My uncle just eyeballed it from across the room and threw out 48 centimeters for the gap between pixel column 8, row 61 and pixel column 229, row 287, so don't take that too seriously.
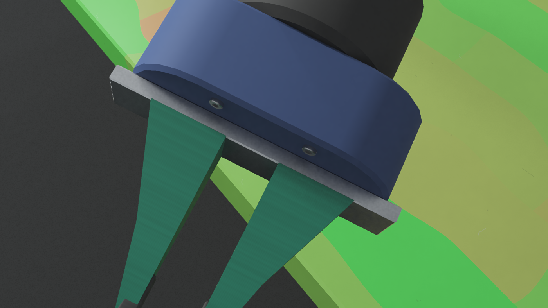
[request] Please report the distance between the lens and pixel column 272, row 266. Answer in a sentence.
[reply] It's about 23.4 centimeters away.
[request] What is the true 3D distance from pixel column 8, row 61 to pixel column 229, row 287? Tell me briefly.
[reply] Looks like 139.6 centimeters.
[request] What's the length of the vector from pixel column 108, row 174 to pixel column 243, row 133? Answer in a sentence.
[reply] I get 111.5 centimeters.
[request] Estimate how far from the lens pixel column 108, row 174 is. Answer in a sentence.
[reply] It's 131.8 centimeters away.
